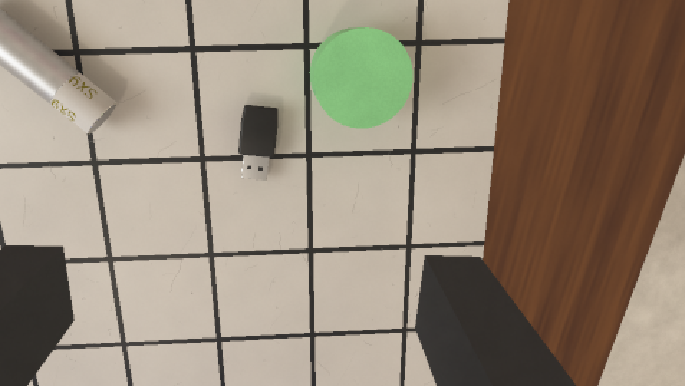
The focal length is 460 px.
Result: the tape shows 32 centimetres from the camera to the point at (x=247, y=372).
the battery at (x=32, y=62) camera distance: 21.5 centimetres.
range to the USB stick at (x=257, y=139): 25.6 centimetres.
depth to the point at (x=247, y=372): 32 centimetres.
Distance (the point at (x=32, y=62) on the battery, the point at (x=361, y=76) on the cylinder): 16.4 centimetres.
